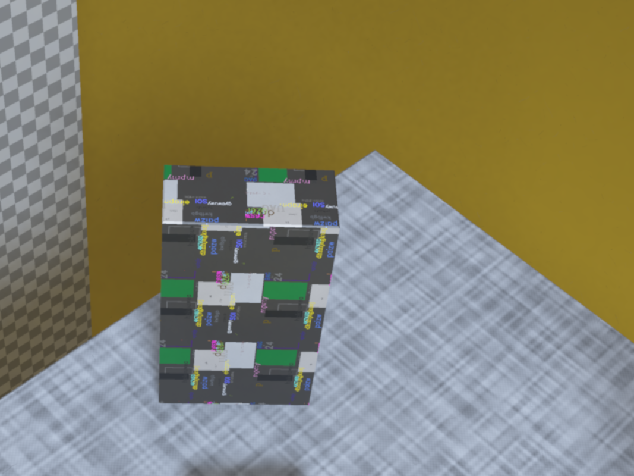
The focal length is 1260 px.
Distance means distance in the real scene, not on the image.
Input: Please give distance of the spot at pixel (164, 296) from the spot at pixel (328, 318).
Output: 15.8cm
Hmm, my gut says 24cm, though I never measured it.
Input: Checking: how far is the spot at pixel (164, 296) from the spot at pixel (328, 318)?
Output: 15.8cm
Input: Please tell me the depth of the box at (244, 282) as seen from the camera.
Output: 66.1cm
